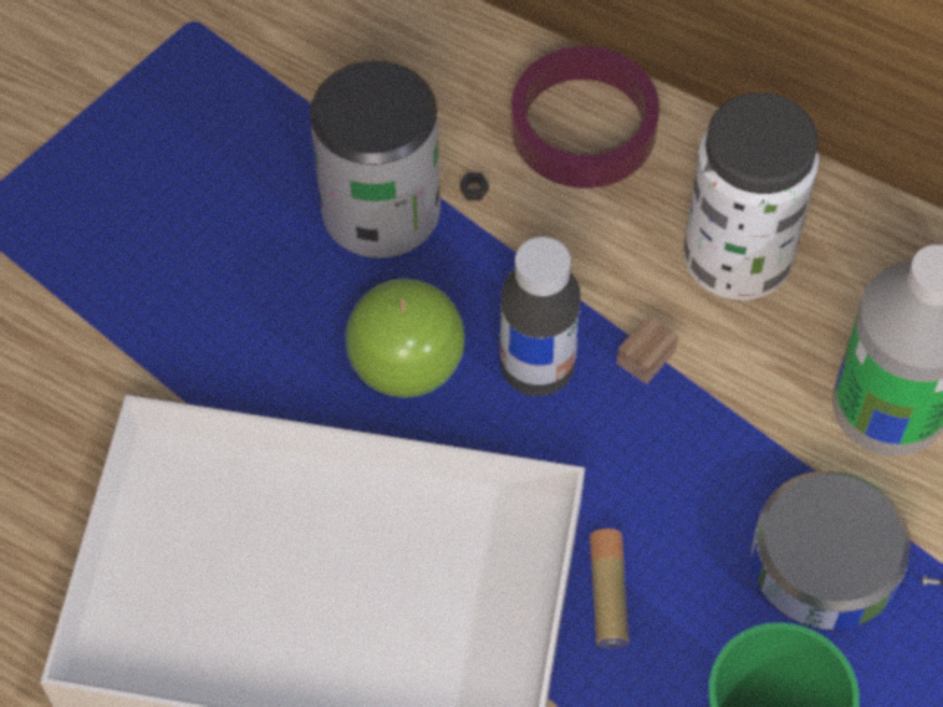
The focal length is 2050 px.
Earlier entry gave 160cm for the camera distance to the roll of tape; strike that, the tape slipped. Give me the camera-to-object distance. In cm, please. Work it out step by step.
Physical size ≈ 9.2 cm
Edge pixels: (512, 117), (657, 117)
Apparent size = 657 − 512 = 145 px
Distance from the camera = focal length × physical size / apparent size = 2050 × 9.2 / 145 = 130.1 cm
